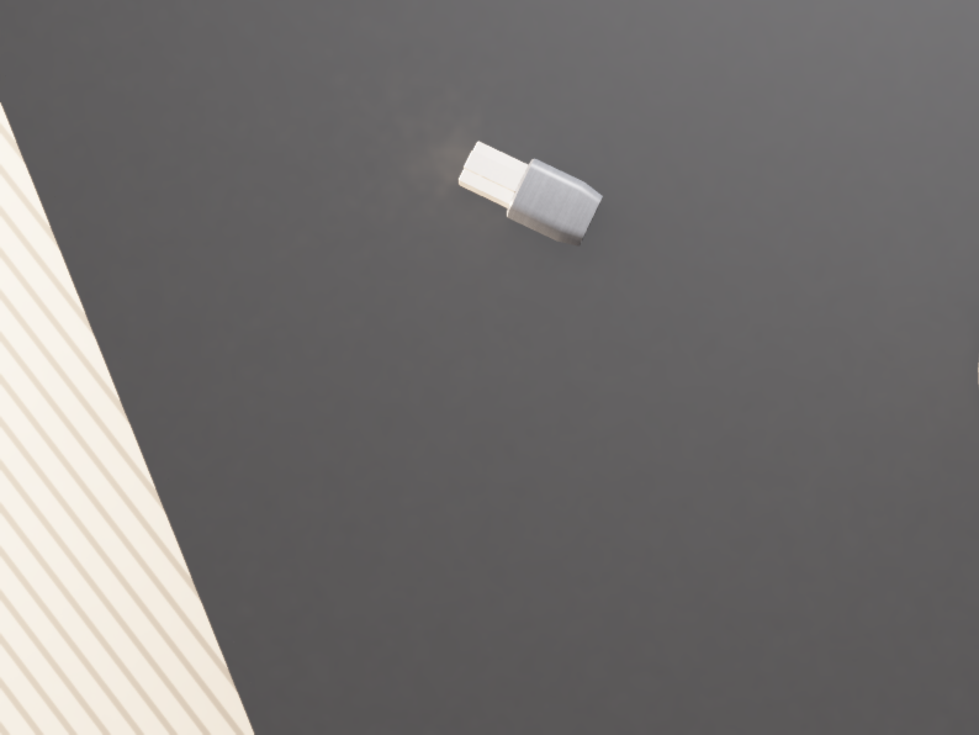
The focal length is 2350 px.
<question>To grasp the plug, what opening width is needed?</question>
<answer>0.7 inches</answer>
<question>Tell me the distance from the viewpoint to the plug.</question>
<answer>24.3 inches</answer>
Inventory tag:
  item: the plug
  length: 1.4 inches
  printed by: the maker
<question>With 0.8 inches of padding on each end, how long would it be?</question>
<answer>3 inches</answer>
